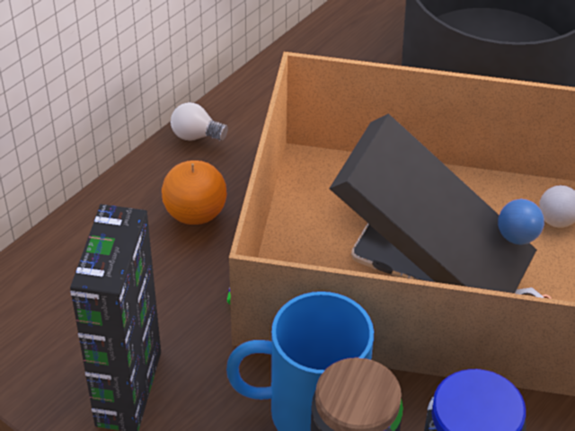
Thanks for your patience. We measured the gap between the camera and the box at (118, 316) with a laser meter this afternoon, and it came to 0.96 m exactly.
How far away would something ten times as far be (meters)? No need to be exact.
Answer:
9.6 m
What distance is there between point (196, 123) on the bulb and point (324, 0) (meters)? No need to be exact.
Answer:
0.37 m
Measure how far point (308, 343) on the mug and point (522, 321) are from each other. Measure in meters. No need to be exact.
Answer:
0.18 m
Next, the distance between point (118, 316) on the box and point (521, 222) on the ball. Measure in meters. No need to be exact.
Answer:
0.37 m
